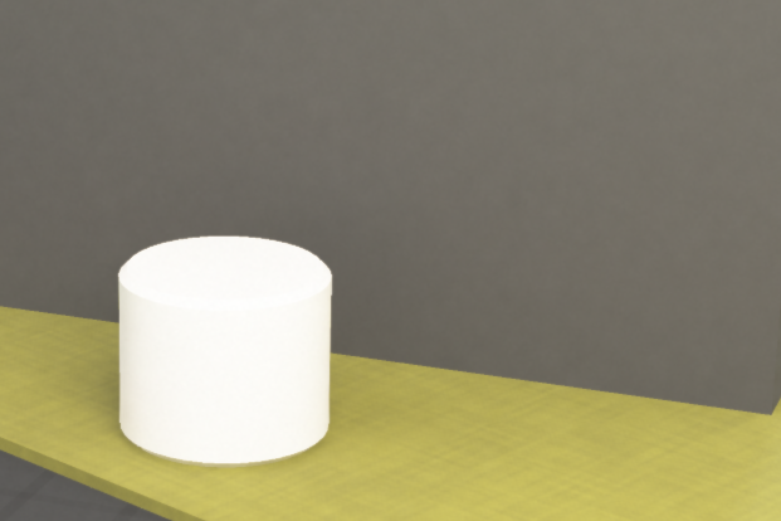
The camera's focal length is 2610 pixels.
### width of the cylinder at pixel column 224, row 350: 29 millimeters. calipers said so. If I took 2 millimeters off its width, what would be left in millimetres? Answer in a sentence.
It works out to 27 millimeters.

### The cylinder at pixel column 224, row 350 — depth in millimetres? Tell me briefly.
354 millimeters from the camera.

